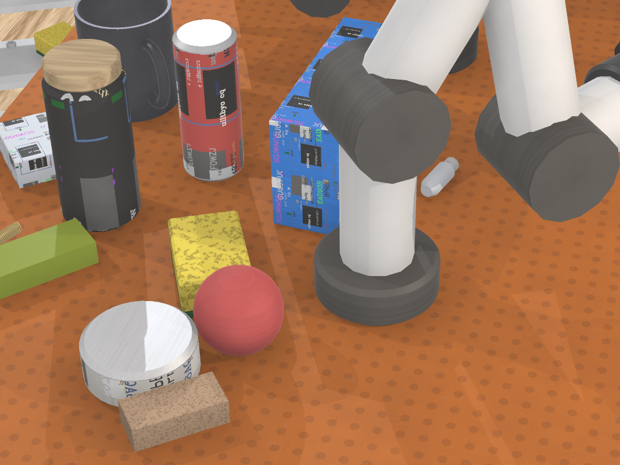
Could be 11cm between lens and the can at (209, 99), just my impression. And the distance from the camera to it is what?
Somewhere near 114.6cm.

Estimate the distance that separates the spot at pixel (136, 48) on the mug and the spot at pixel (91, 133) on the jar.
They're about 17.7cm apart.

